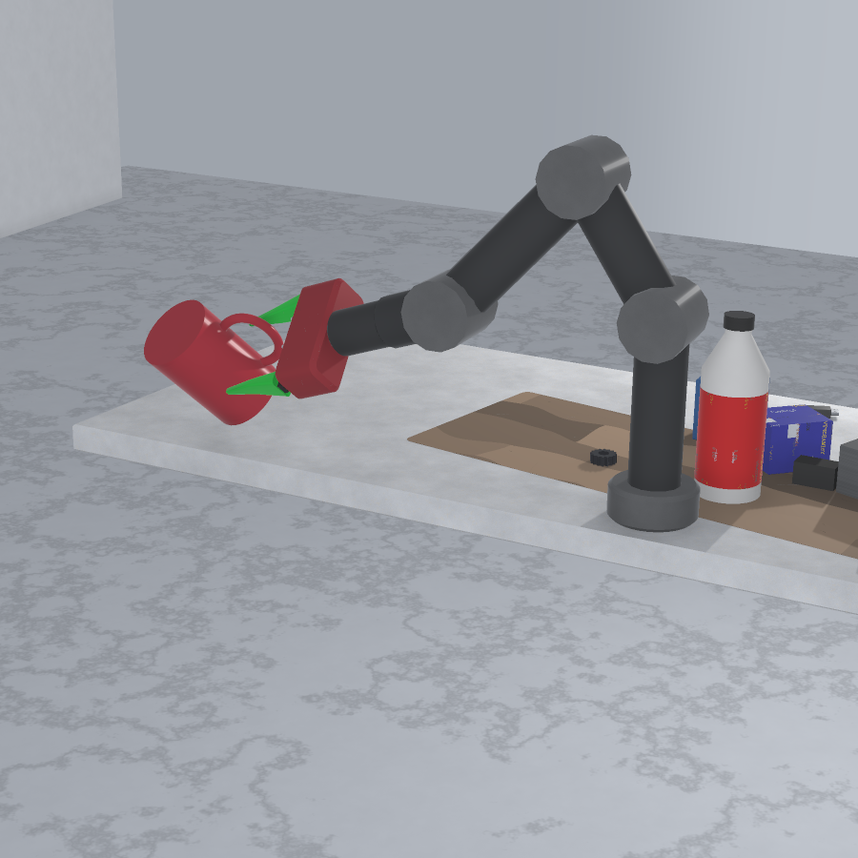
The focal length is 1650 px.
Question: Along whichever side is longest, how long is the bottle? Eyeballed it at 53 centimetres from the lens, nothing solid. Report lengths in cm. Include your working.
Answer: Distance ≈ 159.1 cm
Edges: (725, 502), (740, 311)
Apparent size = √((740 - 725)² + (502 - 311)²) = 192 px
True size = distance × apparent size / focal length = 159.1 × 192 / 1650 = 18.5 cm
